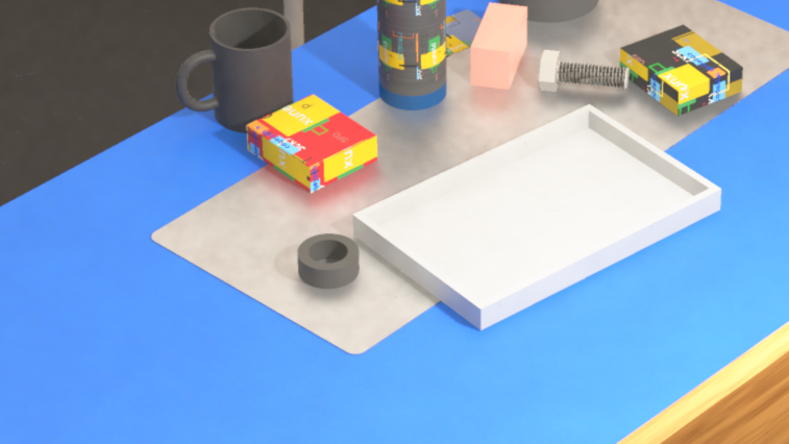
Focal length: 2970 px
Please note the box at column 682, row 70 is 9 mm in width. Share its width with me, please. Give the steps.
9 mm can't be right, so I'll go by the picture.
Distance from the camera ≈ 261.8 cm
Edges: (641, 39), (720, 99)
Apparent size = √((720 − 641)² + (99 − 39)²) = 99 px
Real size = distance from the camera × apparent size ÷ focal length = 261.8 × 99 ÷ 2970 = 8.7 cm
